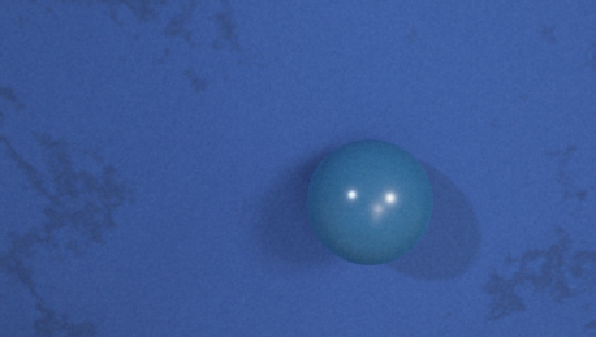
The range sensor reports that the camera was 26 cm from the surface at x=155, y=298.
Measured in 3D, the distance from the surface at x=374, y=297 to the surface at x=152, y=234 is 11.2 cm.
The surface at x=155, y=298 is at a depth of 26 cm.
